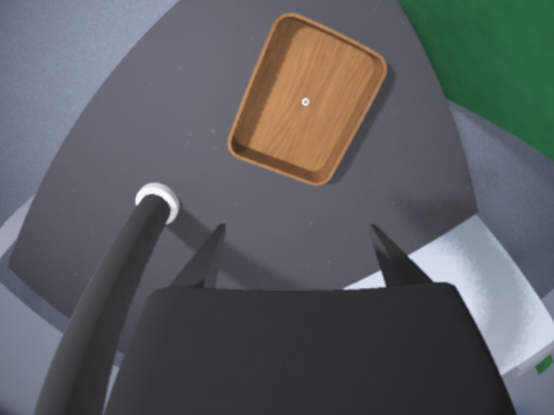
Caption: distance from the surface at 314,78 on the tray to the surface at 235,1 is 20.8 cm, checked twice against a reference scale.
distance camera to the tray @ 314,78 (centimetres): 46.6
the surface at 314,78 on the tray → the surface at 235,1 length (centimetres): 20.8
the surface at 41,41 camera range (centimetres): 111.7
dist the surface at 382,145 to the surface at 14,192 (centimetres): 310
